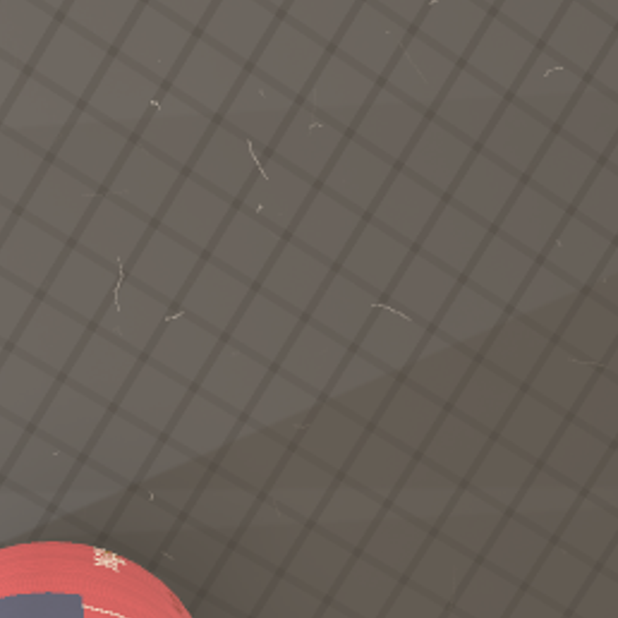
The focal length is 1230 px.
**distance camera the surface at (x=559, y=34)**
28.5 cm

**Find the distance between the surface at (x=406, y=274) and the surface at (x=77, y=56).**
8.6 cm

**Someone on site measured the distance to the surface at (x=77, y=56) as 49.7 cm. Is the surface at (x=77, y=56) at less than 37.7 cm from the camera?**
No

